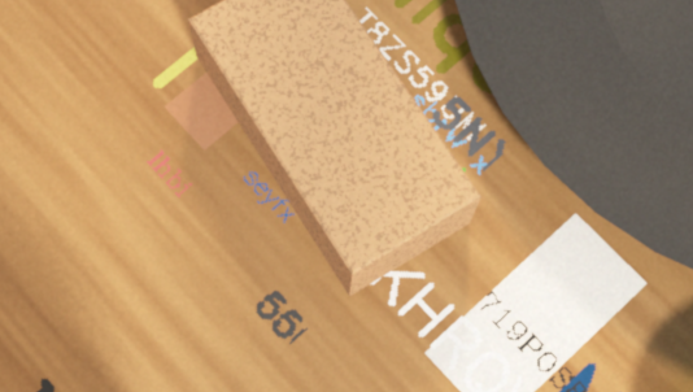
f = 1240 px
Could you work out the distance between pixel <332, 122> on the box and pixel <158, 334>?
3.6 inches.

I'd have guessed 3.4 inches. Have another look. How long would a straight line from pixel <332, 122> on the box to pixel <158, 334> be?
3.6 inches.

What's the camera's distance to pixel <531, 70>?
16.7 inches.

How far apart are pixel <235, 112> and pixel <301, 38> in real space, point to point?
1.5 inches.

